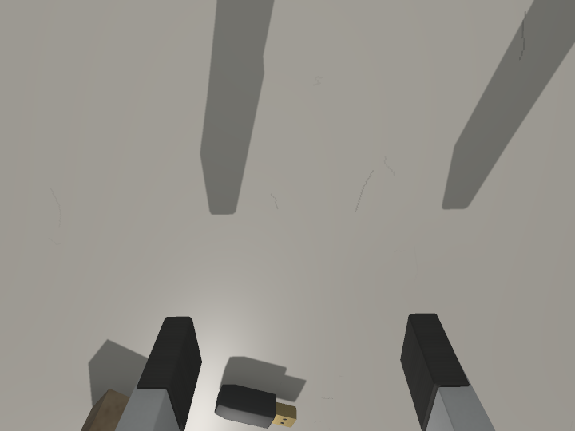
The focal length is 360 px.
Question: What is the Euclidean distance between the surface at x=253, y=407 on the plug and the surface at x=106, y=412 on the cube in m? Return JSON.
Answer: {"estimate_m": 0.073}

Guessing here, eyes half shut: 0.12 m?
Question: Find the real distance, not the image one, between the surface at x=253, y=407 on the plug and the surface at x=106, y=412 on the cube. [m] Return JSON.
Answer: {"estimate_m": 0.073}

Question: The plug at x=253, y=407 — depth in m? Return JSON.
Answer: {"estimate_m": 0.174}

